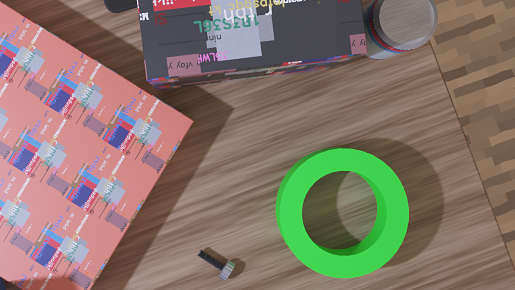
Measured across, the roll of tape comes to 0.114 m.
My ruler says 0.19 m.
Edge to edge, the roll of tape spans 0.19 m.
